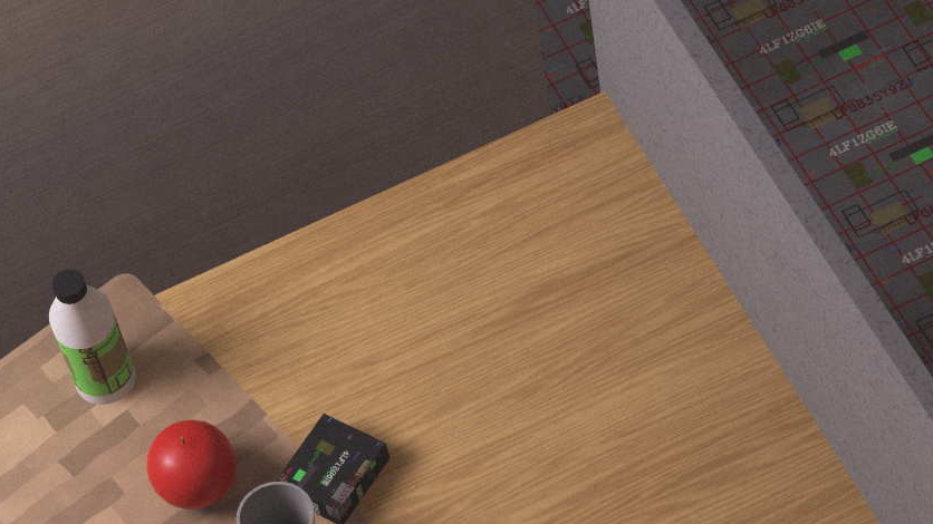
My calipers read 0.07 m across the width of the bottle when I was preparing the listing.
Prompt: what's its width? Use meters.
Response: 0.07

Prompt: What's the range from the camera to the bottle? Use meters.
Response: 3.65

